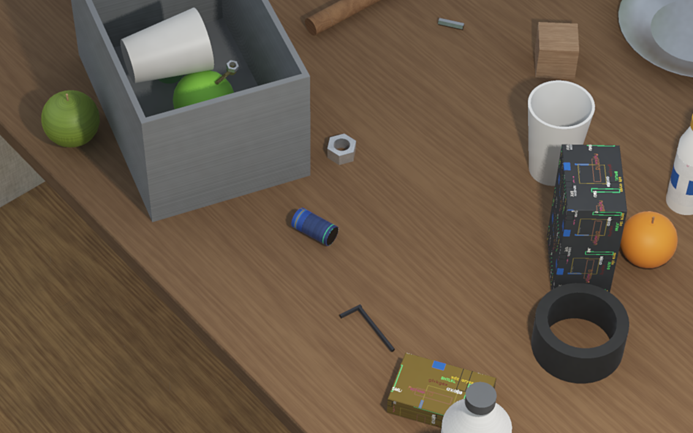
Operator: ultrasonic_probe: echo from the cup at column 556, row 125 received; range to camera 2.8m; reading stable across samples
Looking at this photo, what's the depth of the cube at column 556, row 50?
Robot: 2.9m
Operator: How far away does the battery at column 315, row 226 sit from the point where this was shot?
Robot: 2.7m
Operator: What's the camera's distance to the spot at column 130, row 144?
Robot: 2.73m
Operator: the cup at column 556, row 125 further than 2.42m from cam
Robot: yes
